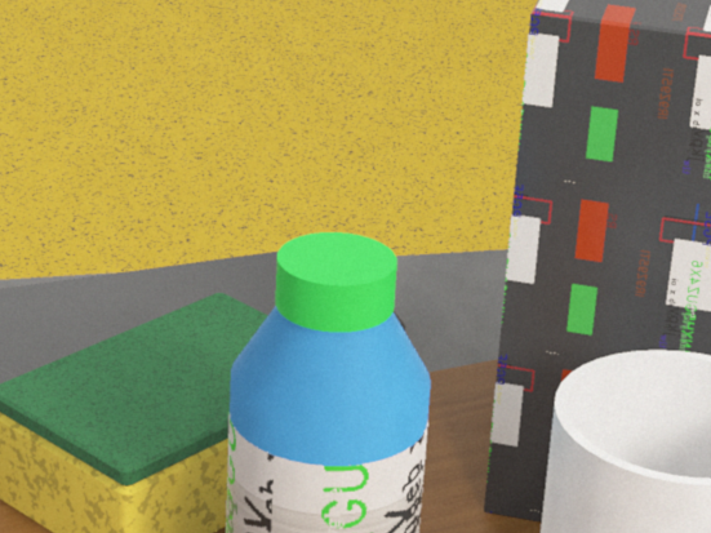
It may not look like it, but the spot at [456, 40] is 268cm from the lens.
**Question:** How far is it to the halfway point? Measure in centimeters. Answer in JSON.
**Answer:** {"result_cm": 134}

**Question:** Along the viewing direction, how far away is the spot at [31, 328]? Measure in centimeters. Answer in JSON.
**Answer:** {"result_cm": 51.3}

